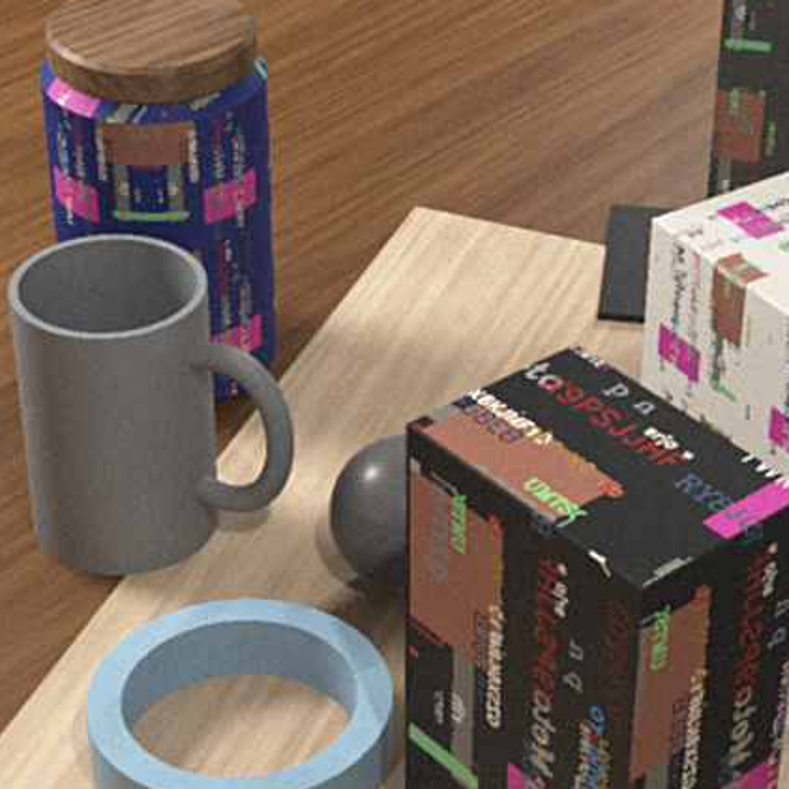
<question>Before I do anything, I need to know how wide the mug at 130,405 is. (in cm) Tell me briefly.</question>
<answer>Somewhere near 9.1 cm.</answer>
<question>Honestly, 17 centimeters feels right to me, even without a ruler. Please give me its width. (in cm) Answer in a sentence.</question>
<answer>It's about 9.1 cm across.</answer>
